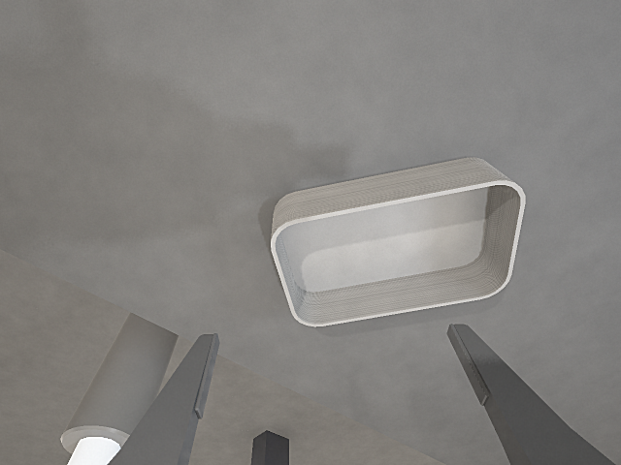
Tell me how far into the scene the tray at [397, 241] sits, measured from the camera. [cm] 27.7 cm
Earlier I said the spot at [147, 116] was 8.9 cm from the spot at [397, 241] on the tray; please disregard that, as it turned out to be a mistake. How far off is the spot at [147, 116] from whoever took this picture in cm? 21.6 cm
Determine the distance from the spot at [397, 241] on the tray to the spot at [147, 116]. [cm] 20.9 cm
